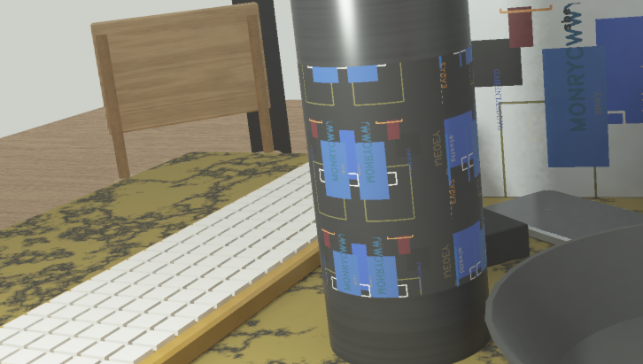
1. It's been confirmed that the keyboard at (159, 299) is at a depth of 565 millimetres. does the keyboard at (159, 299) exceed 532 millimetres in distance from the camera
yep
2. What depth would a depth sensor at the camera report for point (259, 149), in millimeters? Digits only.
3457
